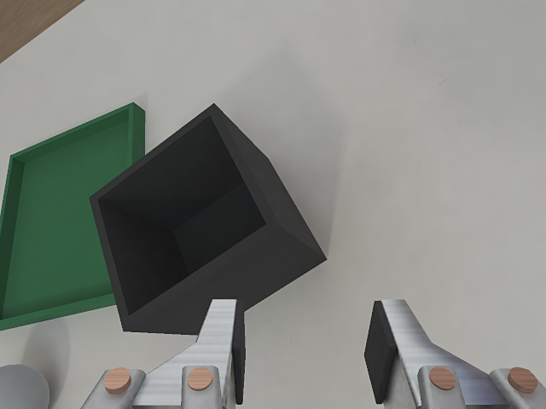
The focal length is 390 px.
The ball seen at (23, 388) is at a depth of 29.1 cm.
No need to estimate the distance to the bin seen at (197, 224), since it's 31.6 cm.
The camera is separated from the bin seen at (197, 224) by 31.6 cm.
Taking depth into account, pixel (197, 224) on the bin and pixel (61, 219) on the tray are 16.2 cm apart.
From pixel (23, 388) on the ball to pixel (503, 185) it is 36.2 cm.
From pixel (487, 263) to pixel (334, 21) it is 22.7 cm.
